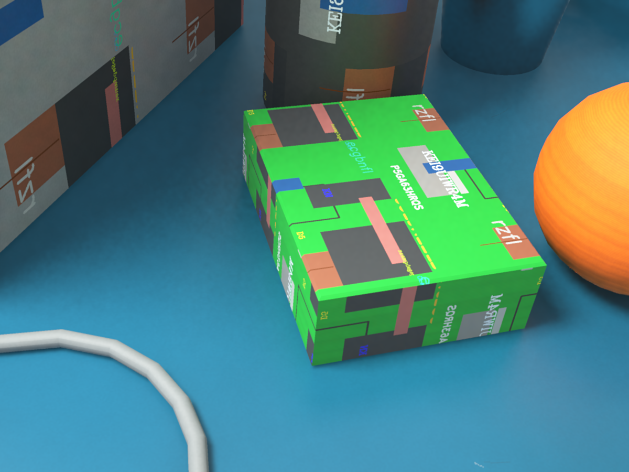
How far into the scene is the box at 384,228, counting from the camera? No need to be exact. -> About 23 centimeters.
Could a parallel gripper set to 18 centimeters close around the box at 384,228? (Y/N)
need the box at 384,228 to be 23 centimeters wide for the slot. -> Y.
